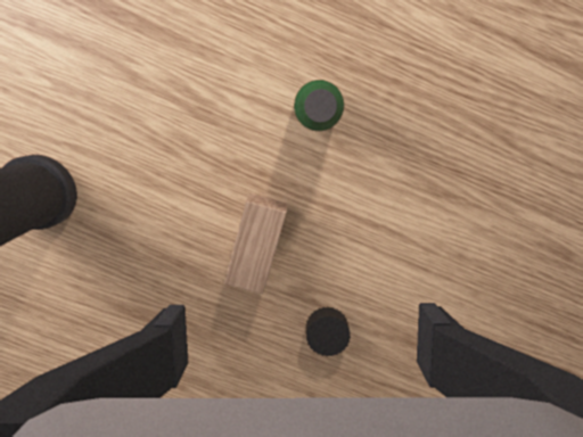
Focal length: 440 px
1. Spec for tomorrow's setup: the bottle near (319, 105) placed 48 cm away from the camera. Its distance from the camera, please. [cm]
41.5
